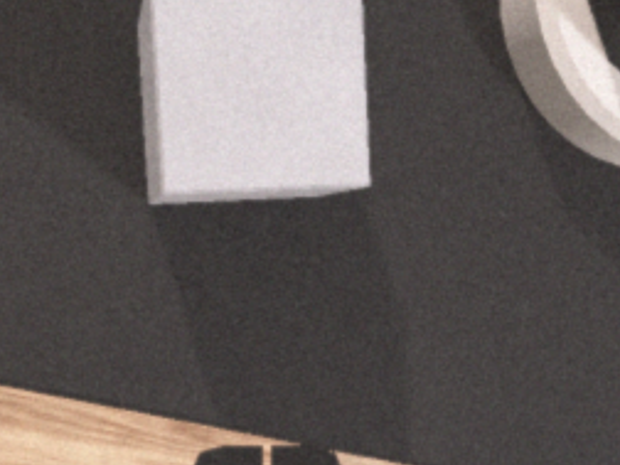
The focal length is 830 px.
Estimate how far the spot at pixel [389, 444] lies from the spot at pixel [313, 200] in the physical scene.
6.6 cm

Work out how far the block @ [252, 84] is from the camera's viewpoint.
16.2 cm

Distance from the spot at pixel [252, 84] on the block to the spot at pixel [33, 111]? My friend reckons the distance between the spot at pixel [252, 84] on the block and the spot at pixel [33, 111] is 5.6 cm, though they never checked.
6.1 cm

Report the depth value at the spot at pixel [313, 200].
20.9 cm

